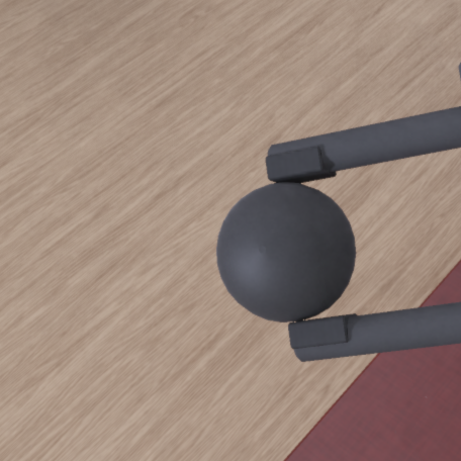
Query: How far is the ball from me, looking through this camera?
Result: About 23 cm.
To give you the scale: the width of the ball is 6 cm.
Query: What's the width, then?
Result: 6 cm.
